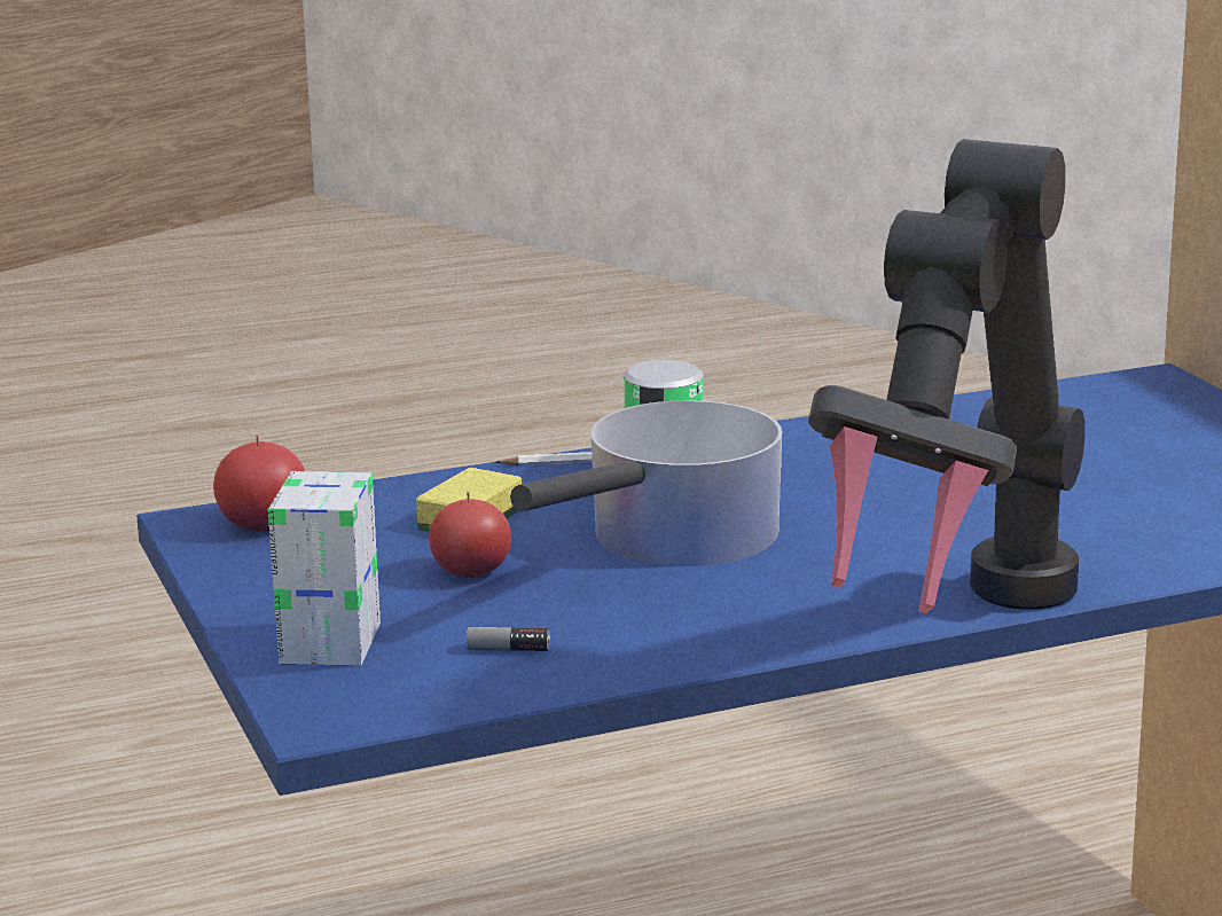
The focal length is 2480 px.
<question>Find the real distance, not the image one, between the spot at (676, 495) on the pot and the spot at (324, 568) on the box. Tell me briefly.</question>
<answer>Looks like 34 cm.</answer>
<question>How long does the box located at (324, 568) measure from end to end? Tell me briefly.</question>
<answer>Looks like 15 cm.</answer>
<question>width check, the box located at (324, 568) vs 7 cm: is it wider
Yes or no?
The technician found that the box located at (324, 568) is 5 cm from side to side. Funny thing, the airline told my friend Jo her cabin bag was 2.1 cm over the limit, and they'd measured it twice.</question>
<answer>No</answer>
